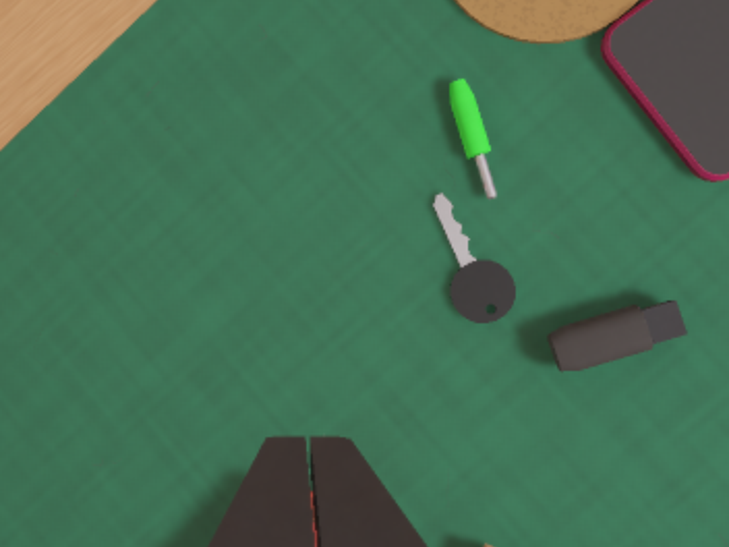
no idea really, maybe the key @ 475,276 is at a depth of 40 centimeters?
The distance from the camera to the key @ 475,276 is 35.9 centimeters.
